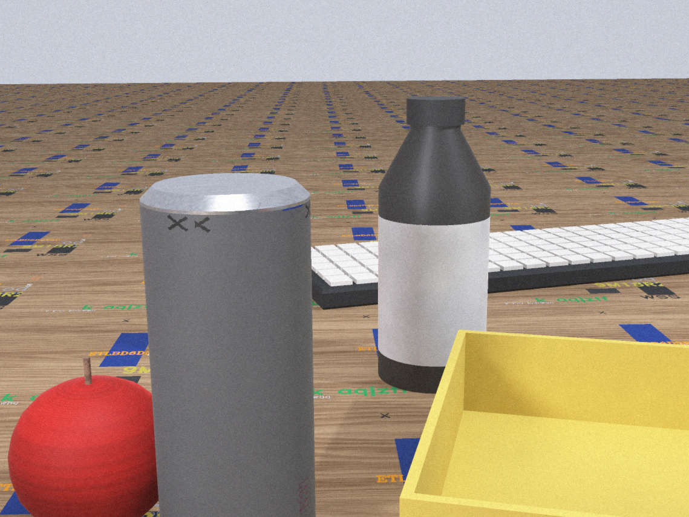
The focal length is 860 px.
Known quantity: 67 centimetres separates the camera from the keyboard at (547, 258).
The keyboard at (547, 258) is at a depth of 67 centimetres.
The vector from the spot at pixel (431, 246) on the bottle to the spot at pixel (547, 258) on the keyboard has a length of 26 centimetres.
